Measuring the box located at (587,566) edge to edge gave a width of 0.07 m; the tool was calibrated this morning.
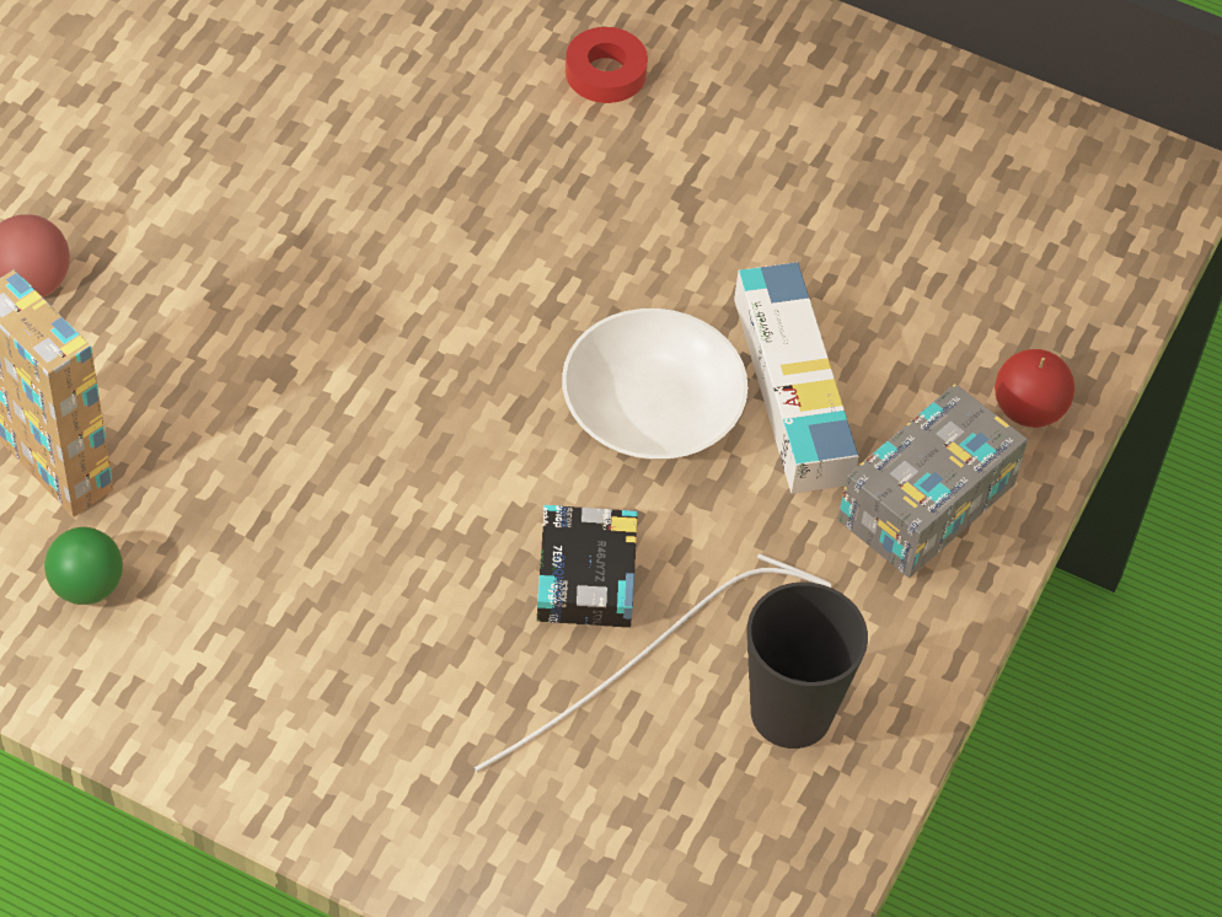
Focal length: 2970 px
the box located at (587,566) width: 0.07 m
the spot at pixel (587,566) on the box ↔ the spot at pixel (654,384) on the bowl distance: 0.2 m
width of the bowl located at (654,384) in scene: 0.14 m
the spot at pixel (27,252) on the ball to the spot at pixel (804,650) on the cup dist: 0.69 m
